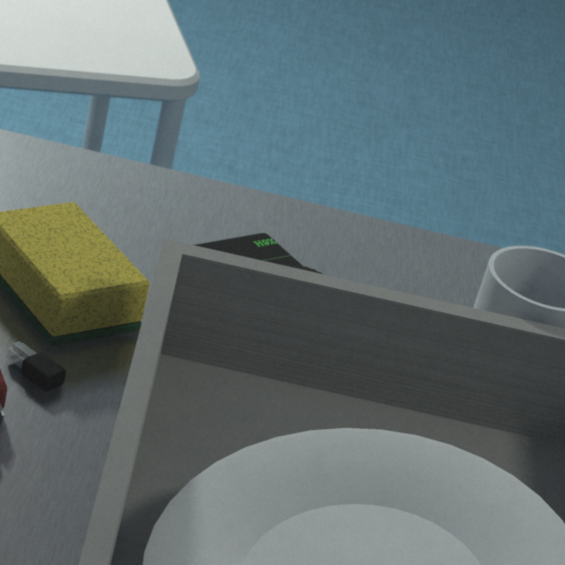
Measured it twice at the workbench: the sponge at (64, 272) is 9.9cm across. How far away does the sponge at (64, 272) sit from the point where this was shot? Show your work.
True span = 9.9 cm, as given
Edges: (19, 308), (106, 236)
Span in pixels = √((106 − 19)² + (308 − 236)²) = 113 px
Focal length ≈ 1710 px
Depth = focal length × true span / span in pixels = 1710 × 9.9 / 113 = 149.8 cm
